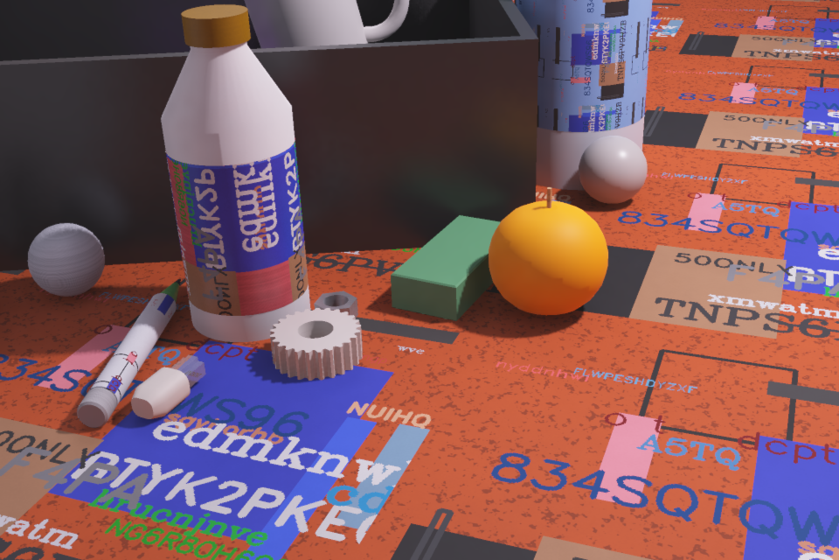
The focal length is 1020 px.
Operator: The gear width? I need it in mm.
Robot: roughly 42 millimeters
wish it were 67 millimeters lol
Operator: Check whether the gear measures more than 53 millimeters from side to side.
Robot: no
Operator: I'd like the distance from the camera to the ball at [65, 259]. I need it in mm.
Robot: 537 millimeters, roughly.
